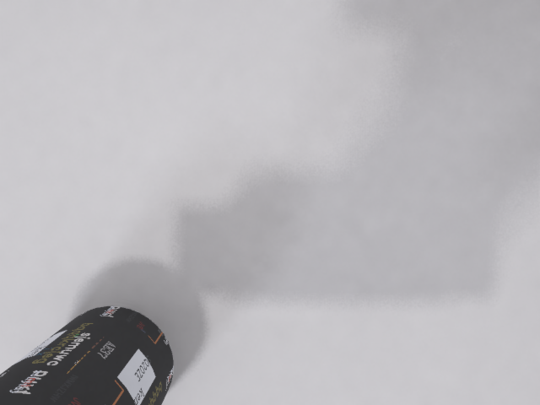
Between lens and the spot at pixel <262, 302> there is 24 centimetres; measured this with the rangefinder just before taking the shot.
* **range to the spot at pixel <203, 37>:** 22.7 centimetres
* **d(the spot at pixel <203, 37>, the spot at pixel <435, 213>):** 17.5 centimetres
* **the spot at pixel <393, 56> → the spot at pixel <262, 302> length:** 16.8 centimetres
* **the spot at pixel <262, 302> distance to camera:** 24 centimetres
